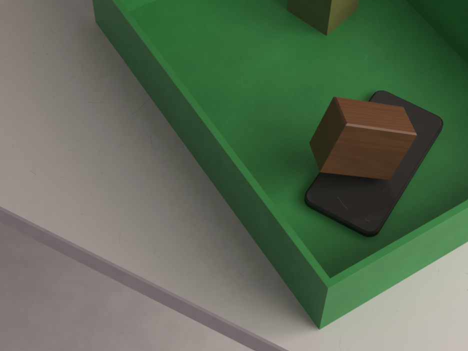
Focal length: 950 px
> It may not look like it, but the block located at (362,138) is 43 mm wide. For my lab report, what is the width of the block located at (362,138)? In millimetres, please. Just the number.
43
